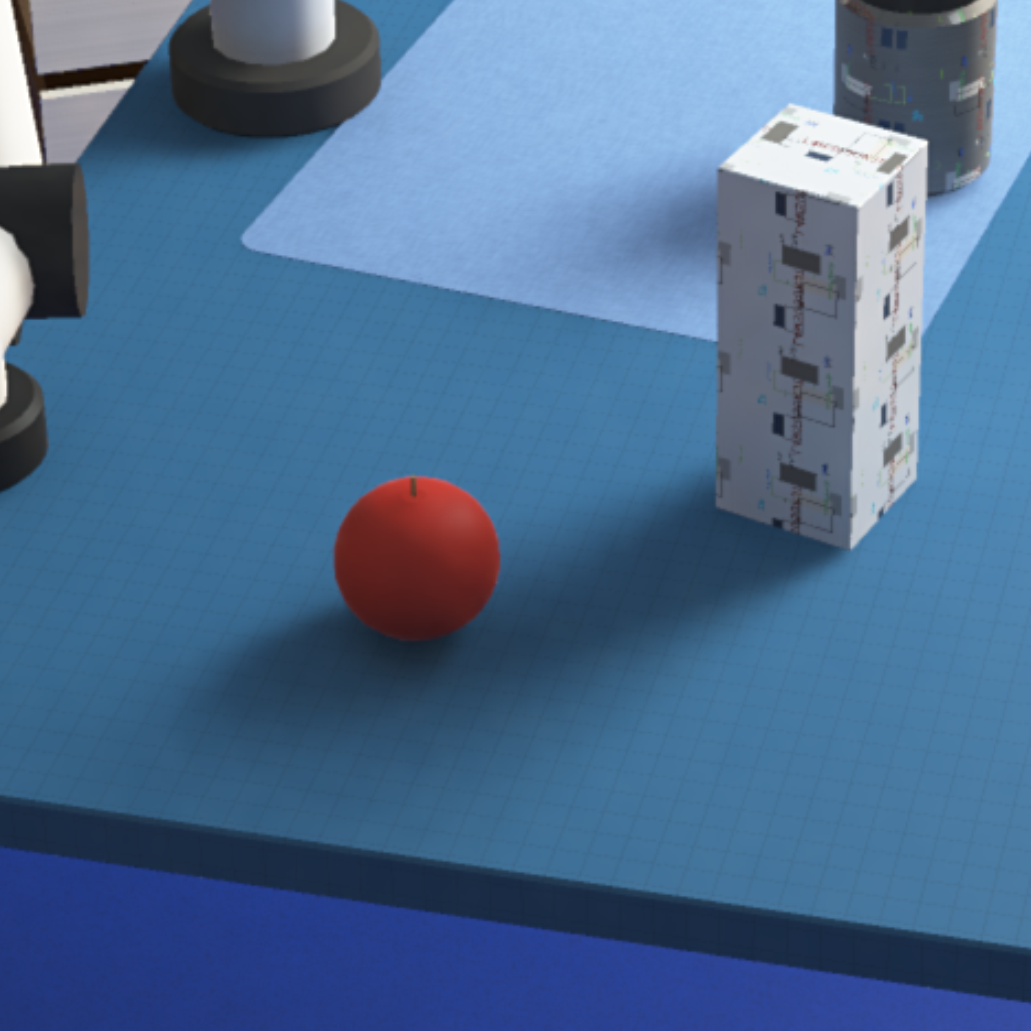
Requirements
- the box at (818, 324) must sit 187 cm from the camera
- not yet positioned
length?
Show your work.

Distance from the camera ≈ 184.5 cm
Edges: (809, 537), (823, 112)
Size in pixels = √((823 − 809)² + (537 − 112)²) = 425 px
Focal length ≈ 3960 px
True size = distance from the camera × size in pixels ÷ focal length = 184.5 × 425 ÷ 3960 = 19.8 cm
